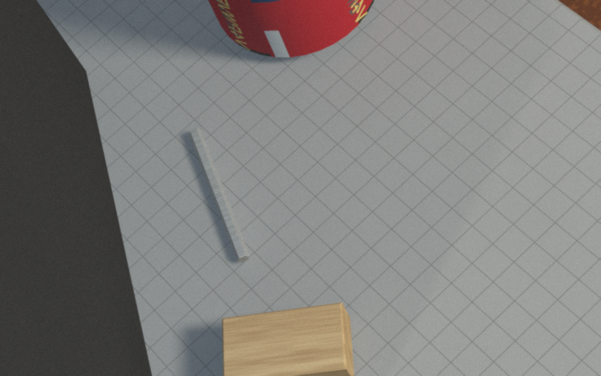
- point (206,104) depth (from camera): 51.5 cm
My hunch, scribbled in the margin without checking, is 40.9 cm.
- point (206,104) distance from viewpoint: 51.5 cm
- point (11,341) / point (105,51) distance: 23.1 cm
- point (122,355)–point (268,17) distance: 14 cm
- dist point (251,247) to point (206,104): 6.9 cm
